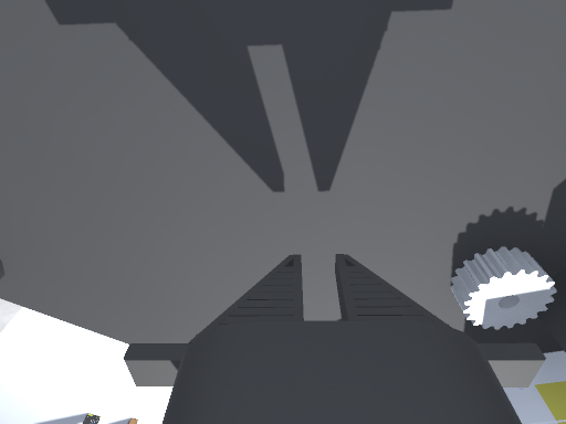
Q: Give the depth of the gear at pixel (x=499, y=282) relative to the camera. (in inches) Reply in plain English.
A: Roughly 6.3 inches.
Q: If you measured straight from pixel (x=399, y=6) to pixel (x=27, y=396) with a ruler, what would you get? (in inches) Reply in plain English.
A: Just about 109.7 inches.
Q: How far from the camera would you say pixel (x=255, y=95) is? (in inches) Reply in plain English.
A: Pixel (x=255, y=95) sits about 5.2 inches away.
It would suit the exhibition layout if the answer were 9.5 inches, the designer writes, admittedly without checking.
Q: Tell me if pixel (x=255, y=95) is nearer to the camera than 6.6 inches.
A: Yep
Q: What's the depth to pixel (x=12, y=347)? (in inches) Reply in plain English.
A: I'd estimate 70.7 inches.
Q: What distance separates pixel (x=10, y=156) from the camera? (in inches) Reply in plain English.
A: I'd estimate 5.8 inches.
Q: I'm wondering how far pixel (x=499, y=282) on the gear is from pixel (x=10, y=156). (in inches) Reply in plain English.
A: Looks like 8.9 inches.
